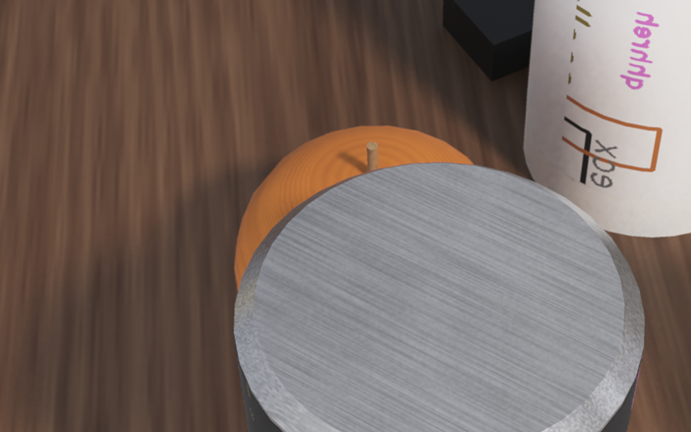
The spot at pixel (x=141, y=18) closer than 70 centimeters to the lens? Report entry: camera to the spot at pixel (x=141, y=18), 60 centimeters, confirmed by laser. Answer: yes
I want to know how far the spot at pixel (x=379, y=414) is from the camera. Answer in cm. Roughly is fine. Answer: 31 centimeters
